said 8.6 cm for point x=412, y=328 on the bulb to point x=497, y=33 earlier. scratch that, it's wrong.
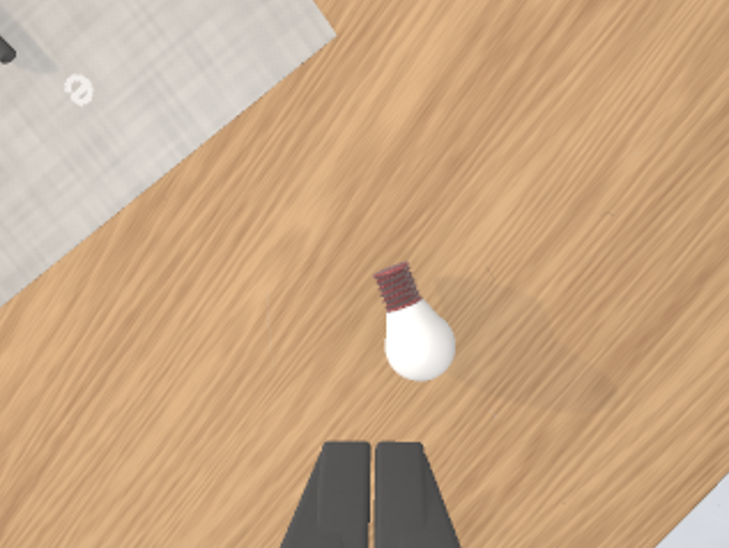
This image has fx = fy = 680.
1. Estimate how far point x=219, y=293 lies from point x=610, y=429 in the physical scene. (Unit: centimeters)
15.6
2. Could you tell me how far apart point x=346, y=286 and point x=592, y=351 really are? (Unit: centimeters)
9.4
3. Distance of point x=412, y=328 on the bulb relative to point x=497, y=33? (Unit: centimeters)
10.4
